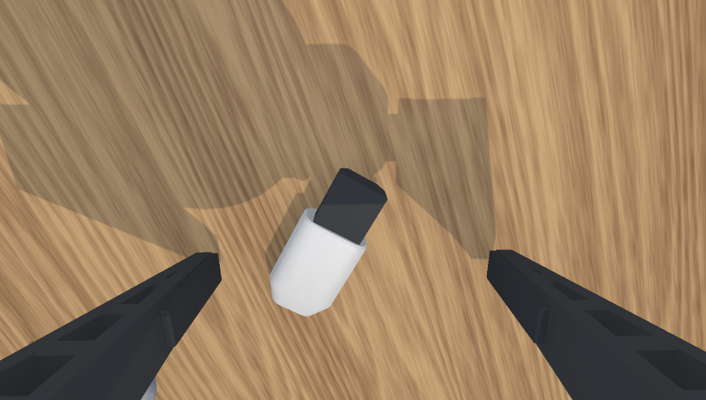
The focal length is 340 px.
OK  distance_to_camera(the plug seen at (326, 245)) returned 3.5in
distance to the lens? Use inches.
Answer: 3.5in
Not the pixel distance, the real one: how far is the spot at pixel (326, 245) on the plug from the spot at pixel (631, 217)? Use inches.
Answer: 3.6in
